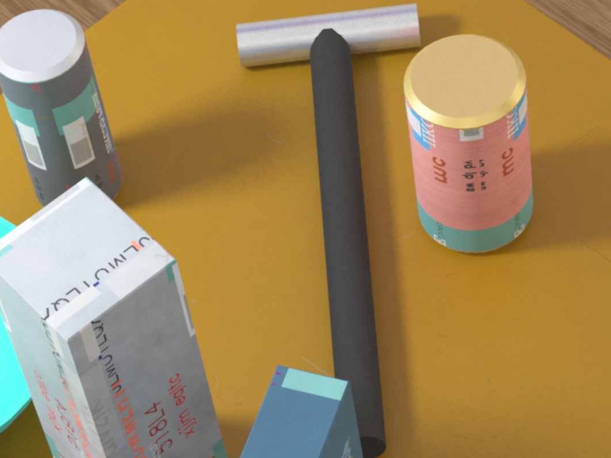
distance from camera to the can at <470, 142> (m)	1.32
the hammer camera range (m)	1.42
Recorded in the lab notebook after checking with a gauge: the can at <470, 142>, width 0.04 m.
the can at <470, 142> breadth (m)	0.04
